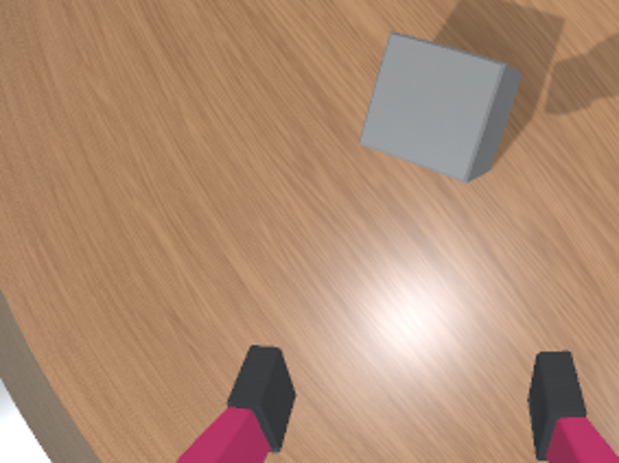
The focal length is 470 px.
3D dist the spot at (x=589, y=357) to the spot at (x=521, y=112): 0.137 m
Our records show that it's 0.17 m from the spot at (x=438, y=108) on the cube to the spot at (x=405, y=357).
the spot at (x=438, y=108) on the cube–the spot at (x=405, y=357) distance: 0.17 m
